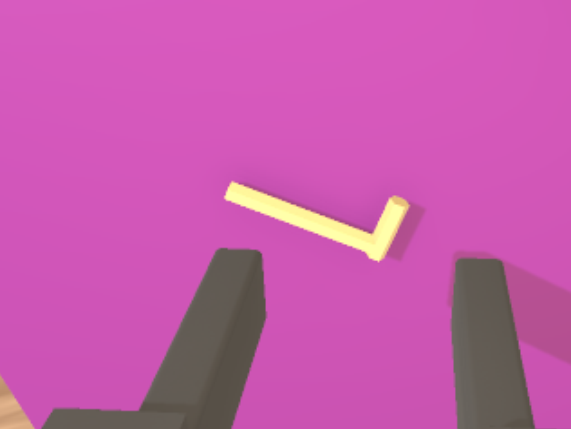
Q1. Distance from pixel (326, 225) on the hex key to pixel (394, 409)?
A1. roughly 77 millimetres

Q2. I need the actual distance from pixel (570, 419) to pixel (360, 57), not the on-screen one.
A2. roughly 144 millimetres

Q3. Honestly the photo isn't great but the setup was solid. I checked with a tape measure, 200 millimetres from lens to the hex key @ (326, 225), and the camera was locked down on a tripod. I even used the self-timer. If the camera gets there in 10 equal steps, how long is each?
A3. 20 millimetres

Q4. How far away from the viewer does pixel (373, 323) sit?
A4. roughly 219 millimetres

